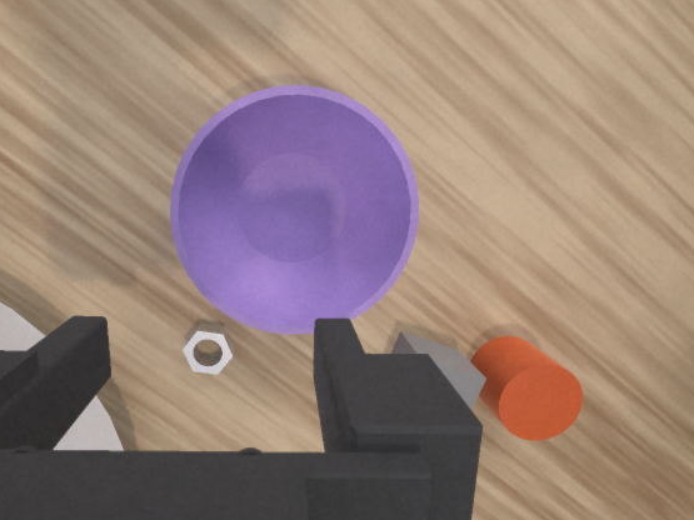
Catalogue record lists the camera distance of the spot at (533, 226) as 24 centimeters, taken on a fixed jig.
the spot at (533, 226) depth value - 24 centimeters
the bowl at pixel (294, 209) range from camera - 21.4 centimeters
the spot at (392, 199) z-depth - 20.1 centimeters
